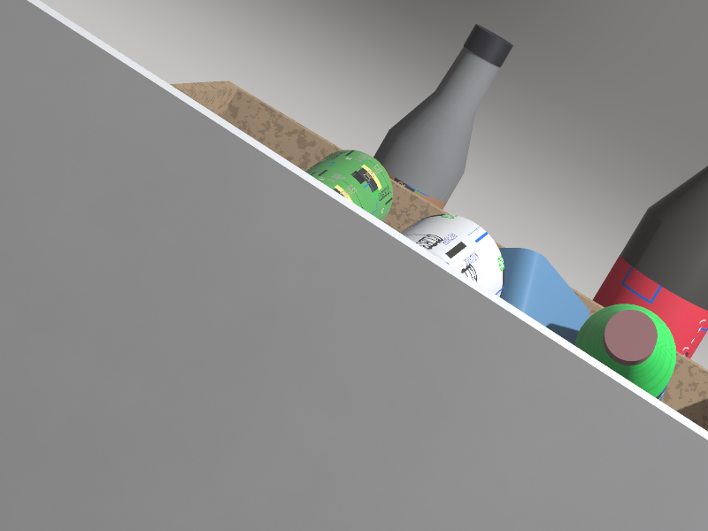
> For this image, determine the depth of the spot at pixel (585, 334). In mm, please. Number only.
1430
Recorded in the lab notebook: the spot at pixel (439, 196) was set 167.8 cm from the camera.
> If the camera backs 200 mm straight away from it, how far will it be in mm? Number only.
1878
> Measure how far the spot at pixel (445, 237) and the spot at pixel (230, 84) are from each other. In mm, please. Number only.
290
